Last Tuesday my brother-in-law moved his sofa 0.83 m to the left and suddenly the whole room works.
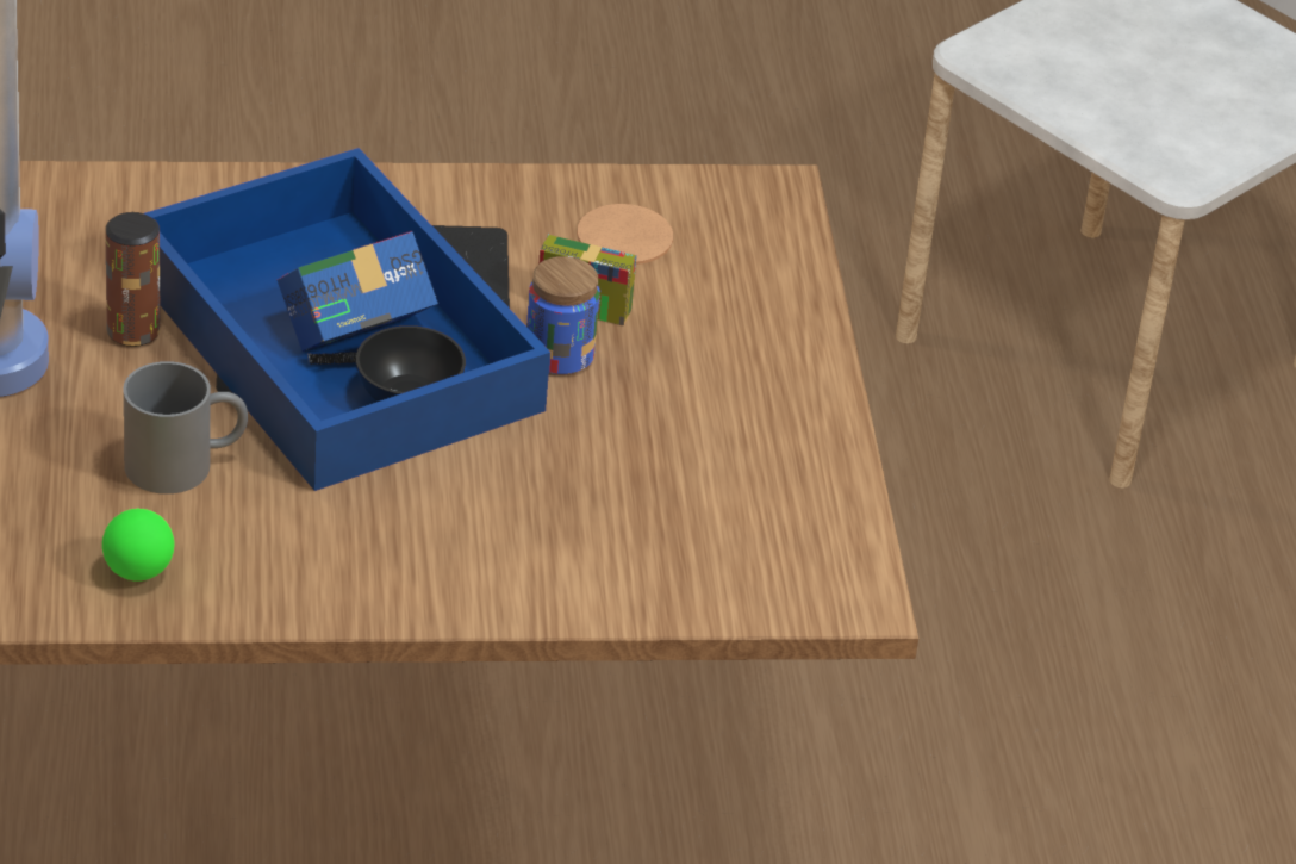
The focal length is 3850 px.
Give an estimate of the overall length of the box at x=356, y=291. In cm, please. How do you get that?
Distance from the camera ≈ 383.0 cm
Endpoints: (289, 313), (425, 268)
Size in the image = √((425 - 289)² + (313 - 268)²) = 143 px
True size = distance from the camera × size in the image / focal length = 383.0 × 143 / 3850 = 14.2 cm
